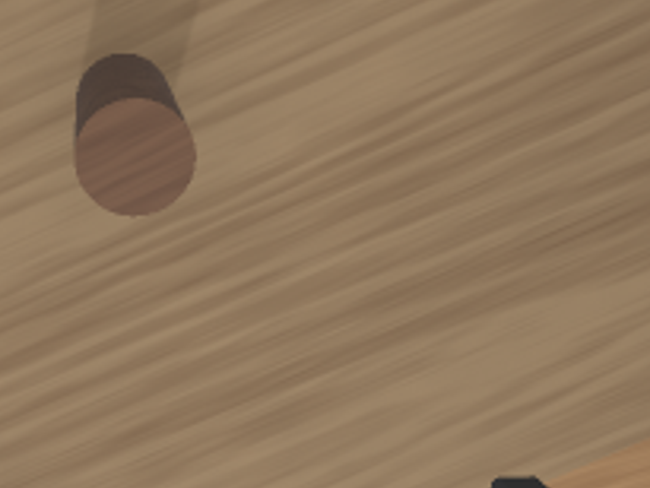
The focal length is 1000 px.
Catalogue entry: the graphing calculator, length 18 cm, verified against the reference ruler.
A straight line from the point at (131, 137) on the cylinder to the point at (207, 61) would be 8 cm long.
